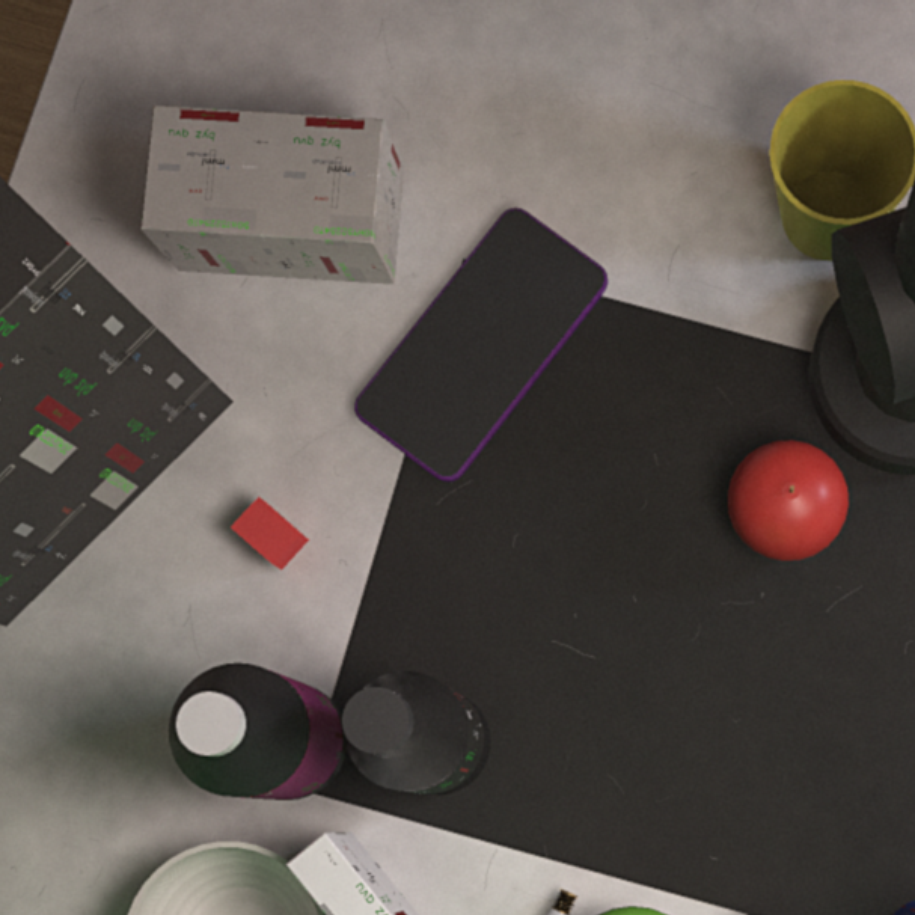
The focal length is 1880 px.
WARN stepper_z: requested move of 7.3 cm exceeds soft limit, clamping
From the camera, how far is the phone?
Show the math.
Physical span ≈ 7.6 cm
Edge pixels: (431, 304), (532, 383)
Span in pixels = √((532 − 431)² + (383 − 304)²) = 128 px
Depth = focal length × physical span ÷ span in pixels = 1880 × 7.6 ÷ 128 = 111.6 cm
